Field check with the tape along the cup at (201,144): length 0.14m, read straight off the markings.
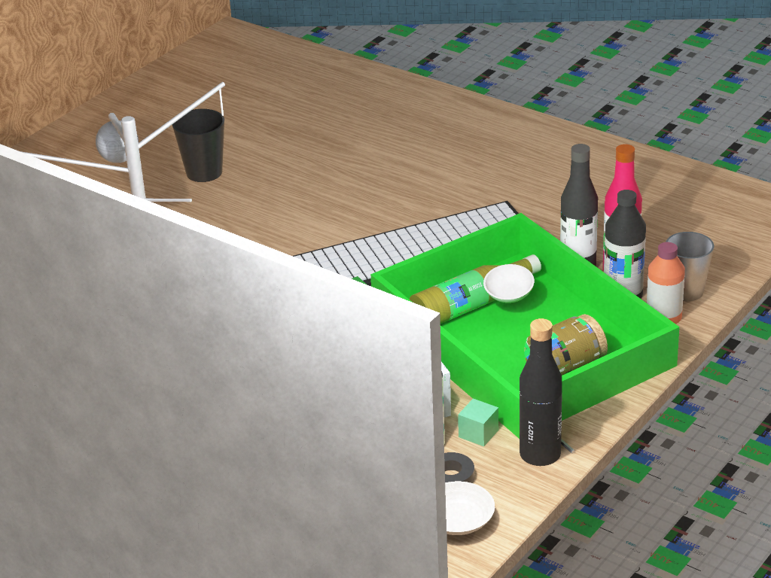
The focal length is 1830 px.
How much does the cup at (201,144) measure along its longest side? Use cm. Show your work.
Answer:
Actual span ≈ 14.0 cm (from the question)
So the length is 14.0 cm.
